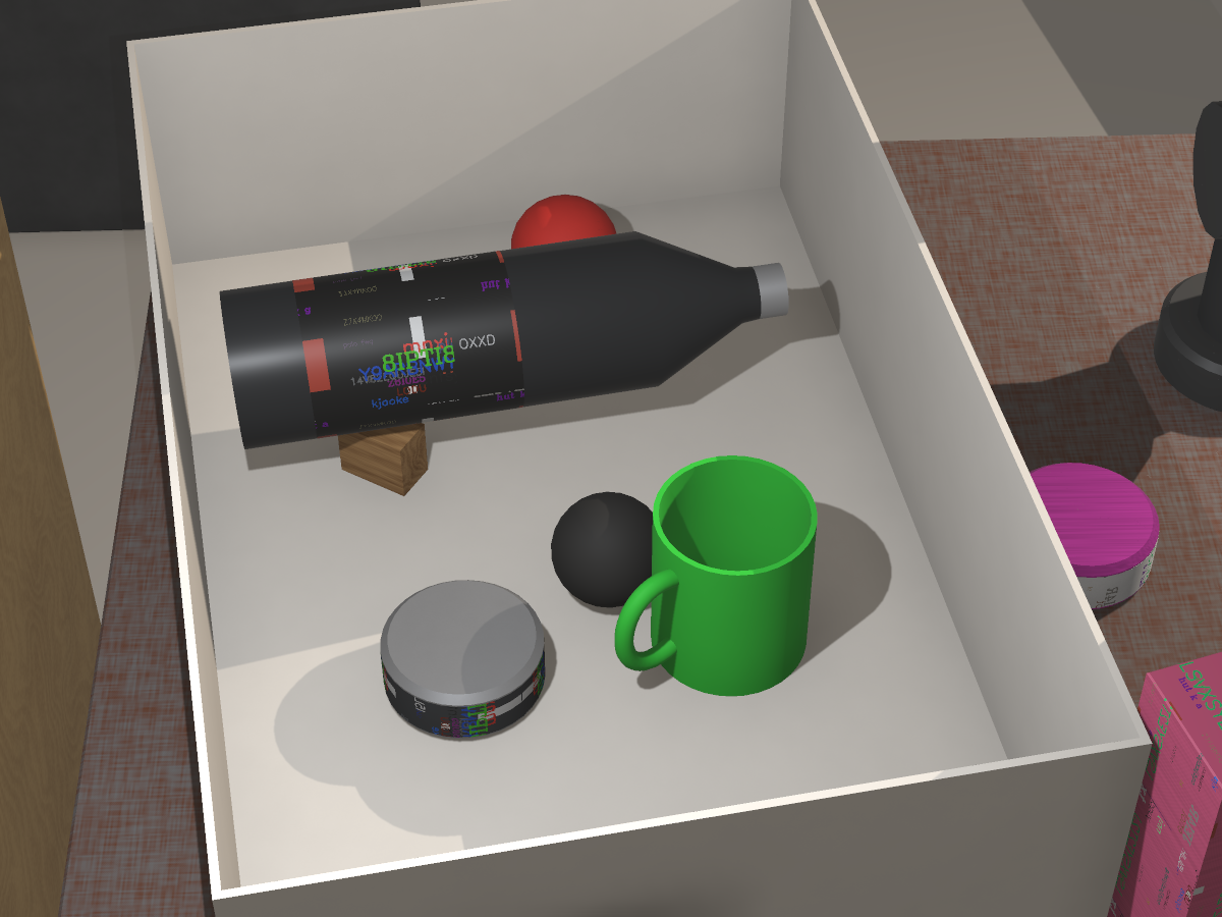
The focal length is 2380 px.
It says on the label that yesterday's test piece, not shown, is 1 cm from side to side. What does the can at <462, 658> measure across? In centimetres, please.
approximately 8.3cm

